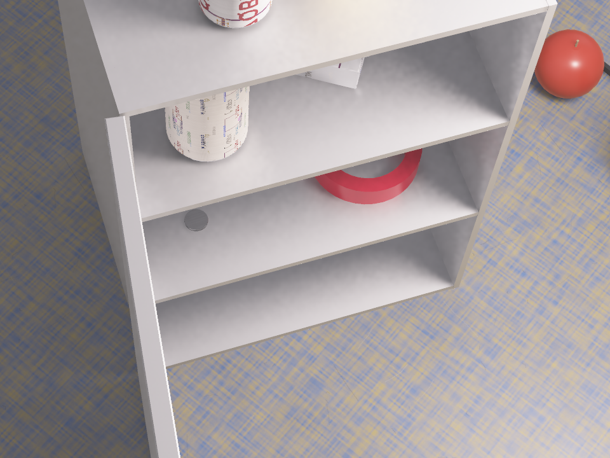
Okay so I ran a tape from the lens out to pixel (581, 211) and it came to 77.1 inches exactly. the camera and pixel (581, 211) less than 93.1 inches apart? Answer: yes
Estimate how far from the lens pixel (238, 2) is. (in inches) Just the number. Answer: 50.3
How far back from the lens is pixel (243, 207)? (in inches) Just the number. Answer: 66.8
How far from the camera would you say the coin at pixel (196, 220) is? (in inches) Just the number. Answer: 66.2
